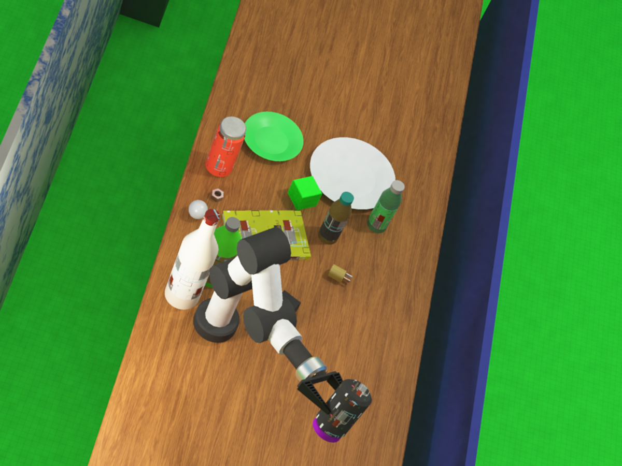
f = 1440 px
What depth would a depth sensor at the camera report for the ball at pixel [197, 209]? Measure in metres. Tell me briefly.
The depth of the ball at pixel [197, 209] is 3.2 meters.
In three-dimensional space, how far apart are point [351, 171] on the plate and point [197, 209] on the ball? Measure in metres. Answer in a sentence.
Taking depth into account, point [351, 171] on the plate and point [197, 209] on the ball are 0.43 meters apart.
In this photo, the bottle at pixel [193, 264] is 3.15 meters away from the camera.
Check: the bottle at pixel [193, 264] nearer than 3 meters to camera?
No
